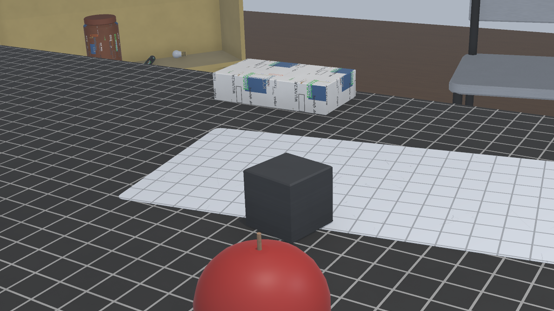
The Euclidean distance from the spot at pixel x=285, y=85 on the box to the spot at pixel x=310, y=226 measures 33.9 cm.
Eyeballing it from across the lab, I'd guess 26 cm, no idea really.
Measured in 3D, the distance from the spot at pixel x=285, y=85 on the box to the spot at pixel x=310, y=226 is 33.9 cm.
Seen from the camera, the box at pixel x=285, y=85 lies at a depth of 88.8 cm.
